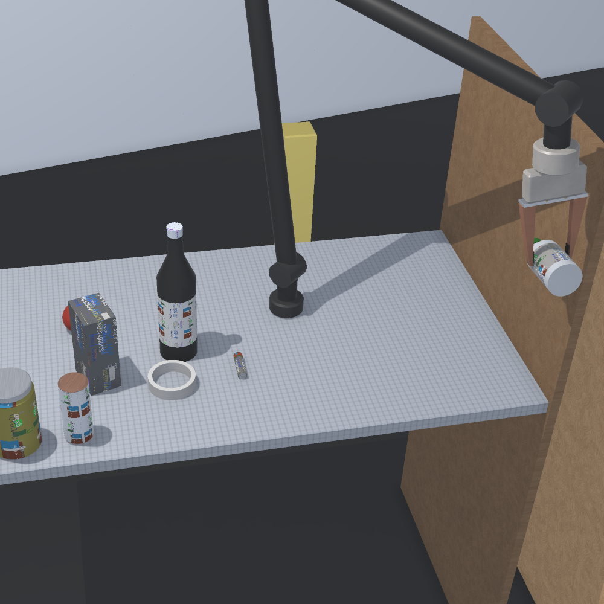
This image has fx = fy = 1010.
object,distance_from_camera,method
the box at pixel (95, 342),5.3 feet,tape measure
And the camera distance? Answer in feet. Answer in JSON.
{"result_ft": 5.3}
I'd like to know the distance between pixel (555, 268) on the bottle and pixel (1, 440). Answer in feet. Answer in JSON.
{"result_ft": 2.8}
